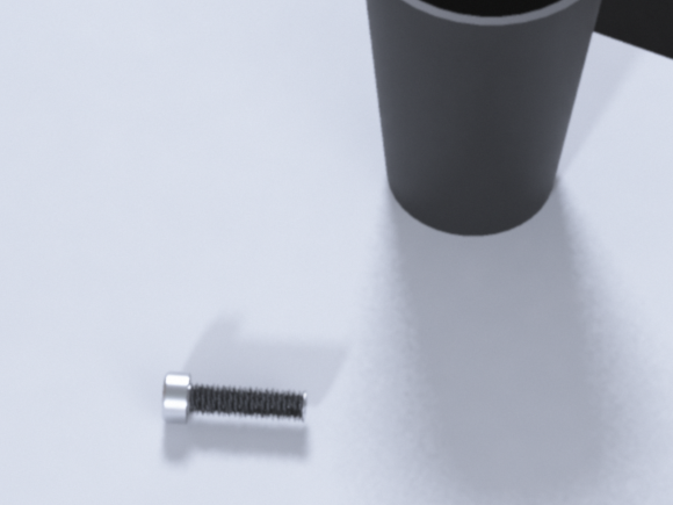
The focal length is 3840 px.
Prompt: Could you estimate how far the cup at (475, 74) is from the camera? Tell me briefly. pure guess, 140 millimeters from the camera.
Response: The camera sees the cup at (475, 74) at a depth of 1116 millimeters.

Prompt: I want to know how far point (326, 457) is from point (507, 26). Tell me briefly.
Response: A straight line from point (326, 457) to point (507, 26) would be 139 millimeters long.

